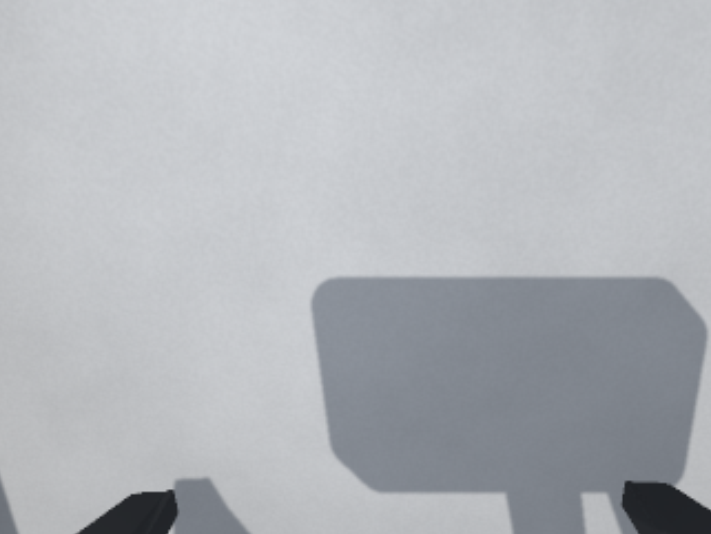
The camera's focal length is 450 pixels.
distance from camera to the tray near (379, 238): 2.9 in
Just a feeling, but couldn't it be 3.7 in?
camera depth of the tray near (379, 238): 2.9 in
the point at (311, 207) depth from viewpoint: 2.9 in
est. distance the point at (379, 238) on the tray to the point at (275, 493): 2.3 in
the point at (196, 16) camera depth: 2.6 in
